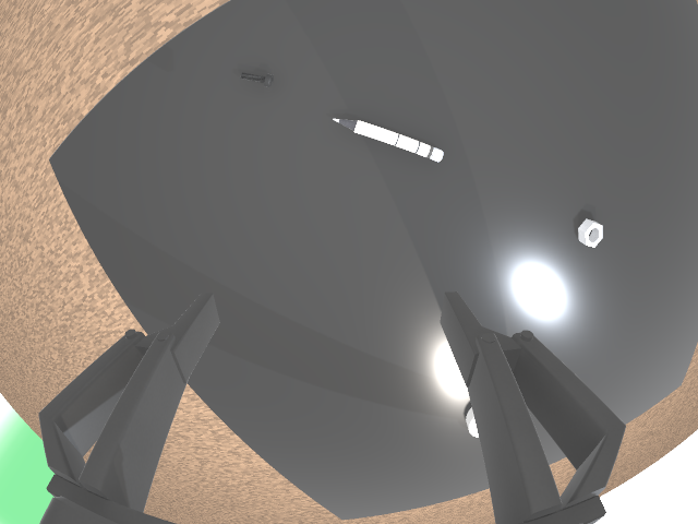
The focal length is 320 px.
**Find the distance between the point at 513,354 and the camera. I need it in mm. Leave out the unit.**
93

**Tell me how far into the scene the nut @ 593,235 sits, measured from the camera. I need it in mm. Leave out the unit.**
273

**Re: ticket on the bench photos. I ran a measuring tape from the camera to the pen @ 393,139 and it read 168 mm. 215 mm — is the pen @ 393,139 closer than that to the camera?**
Yes.

